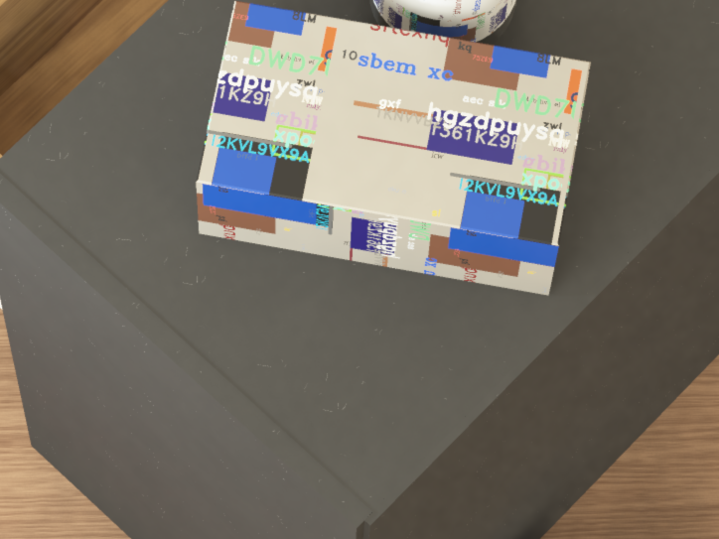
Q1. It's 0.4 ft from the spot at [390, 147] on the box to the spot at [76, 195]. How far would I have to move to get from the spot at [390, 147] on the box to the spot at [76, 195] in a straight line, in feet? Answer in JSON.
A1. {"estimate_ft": 0.4}

